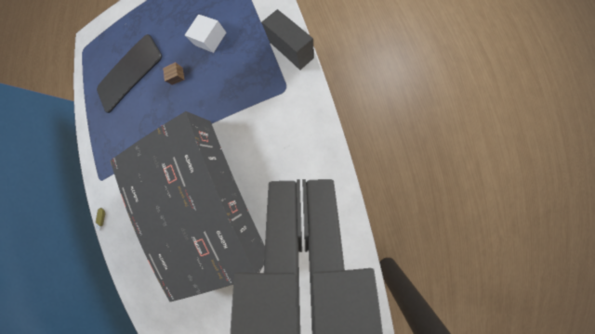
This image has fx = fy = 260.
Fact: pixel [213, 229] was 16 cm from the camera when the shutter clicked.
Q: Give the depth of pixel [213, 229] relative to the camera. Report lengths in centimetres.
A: 16 cm
